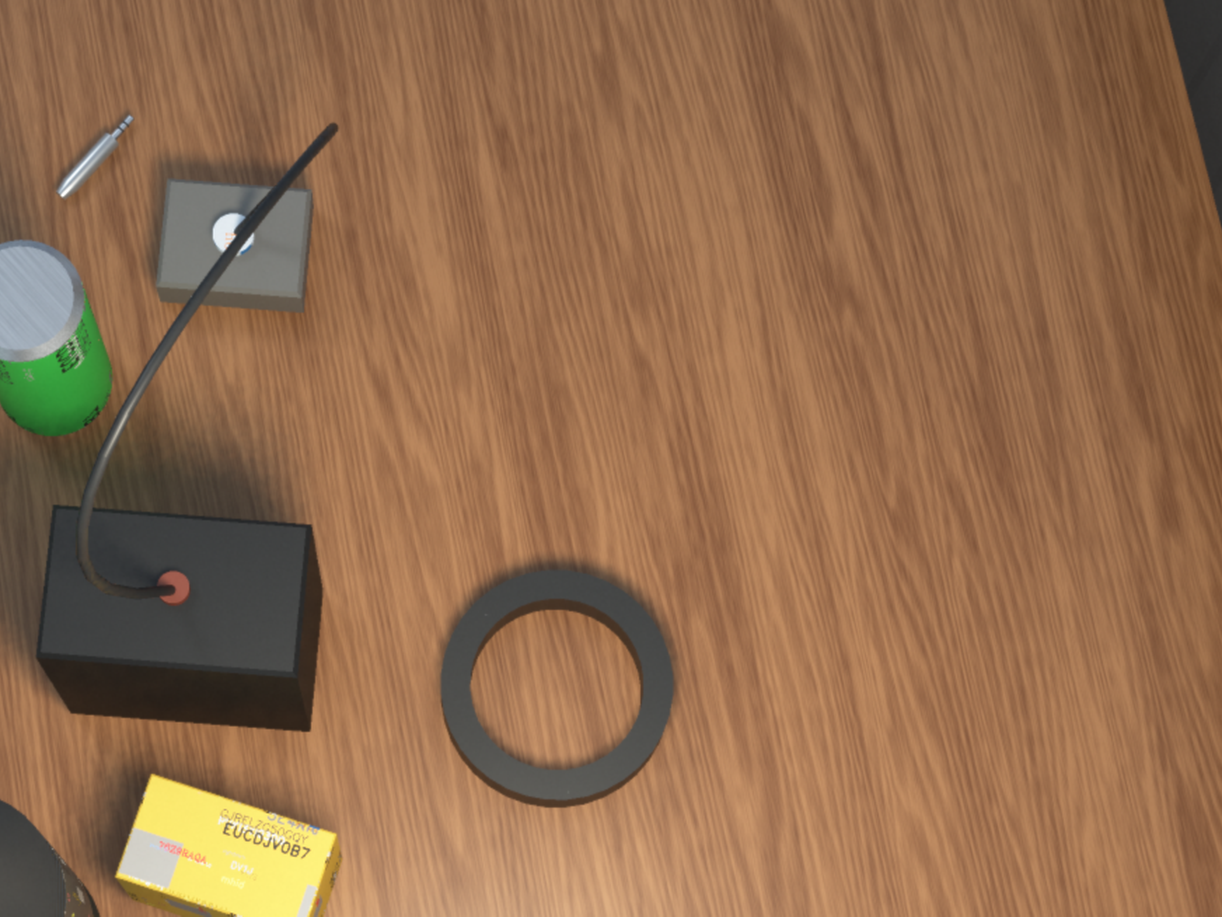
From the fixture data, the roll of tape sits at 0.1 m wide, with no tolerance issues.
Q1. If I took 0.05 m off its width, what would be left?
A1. 0.05 m

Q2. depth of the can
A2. Roughly 1.44 m

